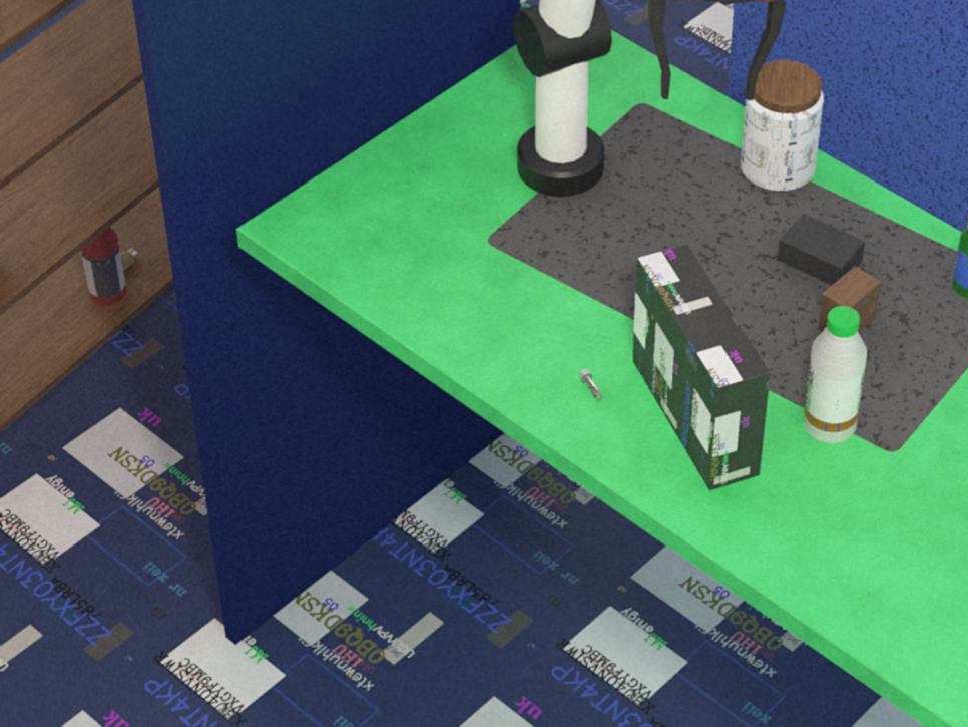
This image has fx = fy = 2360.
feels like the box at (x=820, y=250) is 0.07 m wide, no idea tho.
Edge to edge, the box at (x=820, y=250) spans 0.06 m.
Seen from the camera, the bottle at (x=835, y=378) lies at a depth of 2.28 m.
